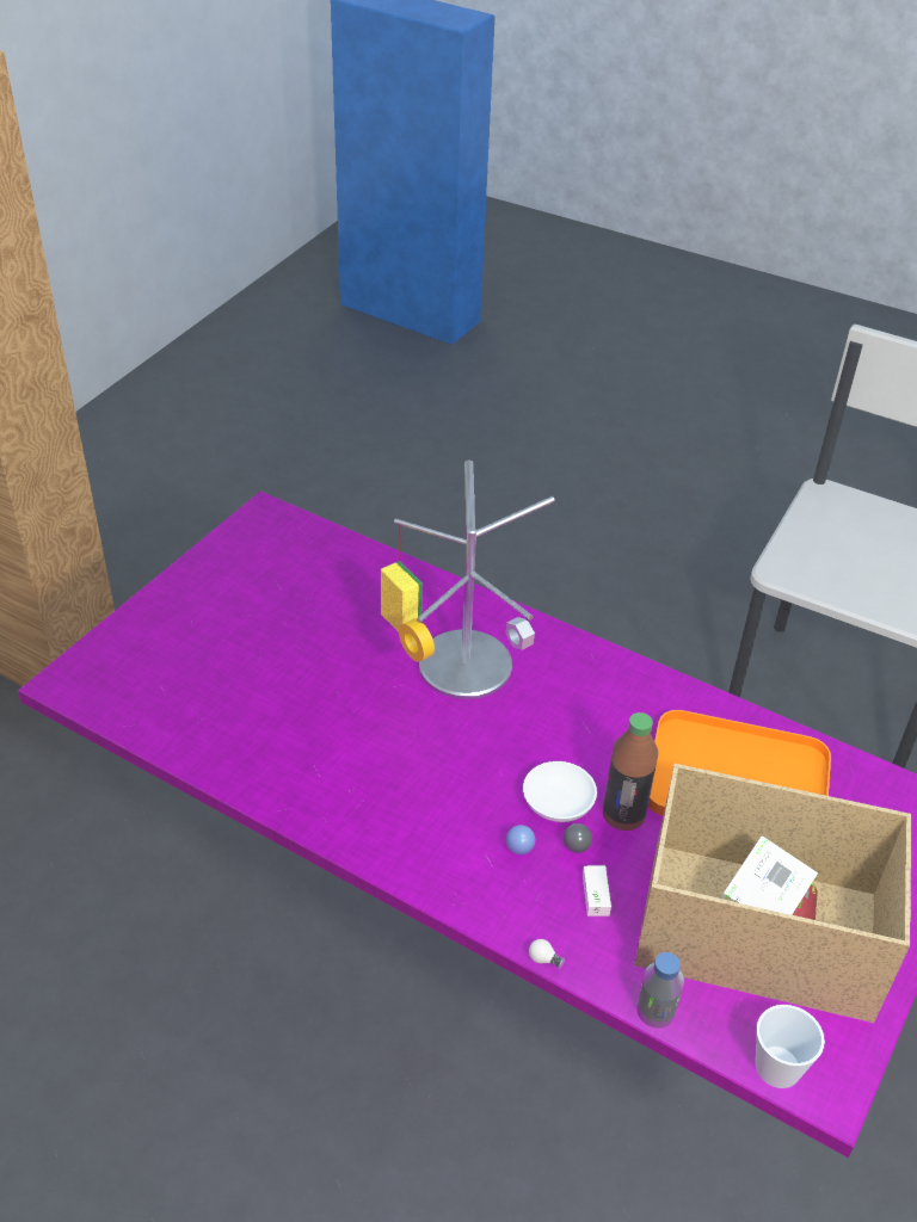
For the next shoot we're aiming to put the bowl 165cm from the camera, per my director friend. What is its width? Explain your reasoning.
Depth ≈ 188.0 cm
Opposite edges: (524, 791), (596, 791)
Span in pixels = 596 - 524 = 72 px
Focal length ≈ 1330 px
Real span = depth * span in pixels / focal length = 188.0 * 72 / 1330 = 10.2 cm
